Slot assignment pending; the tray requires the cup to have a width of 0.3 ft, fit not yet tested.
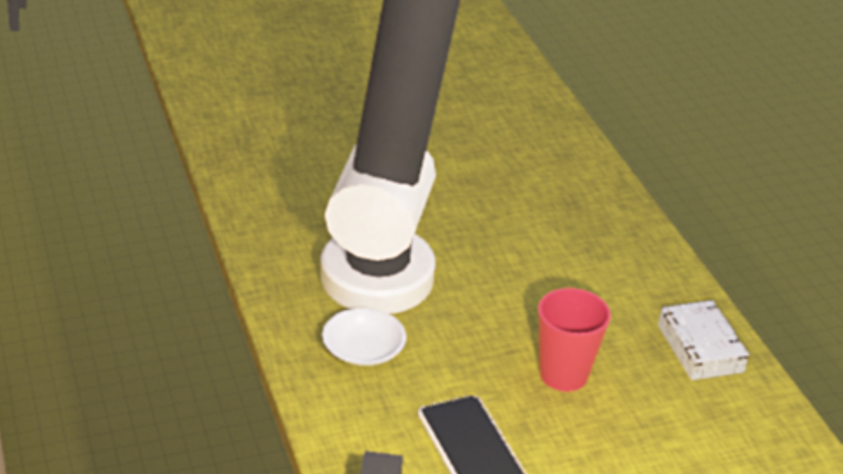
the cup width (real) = 0.2 ft
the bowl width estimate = 0.3 ft
